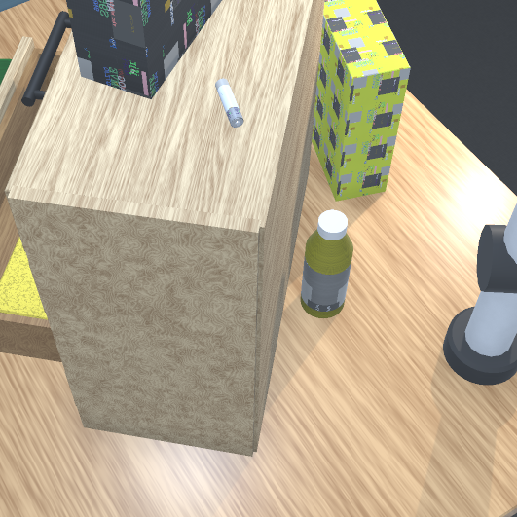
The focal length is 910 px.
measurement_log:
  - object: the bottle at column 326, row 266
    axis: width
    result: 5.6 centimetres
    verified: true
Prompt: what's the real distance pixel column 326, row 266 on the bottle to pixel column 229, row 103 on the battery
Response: 35.8 centimetres

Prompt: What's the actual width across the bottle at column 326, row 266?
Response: 5.6 centimetres

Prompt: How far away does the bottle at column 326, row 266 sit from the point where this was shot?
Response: 111 centimetres

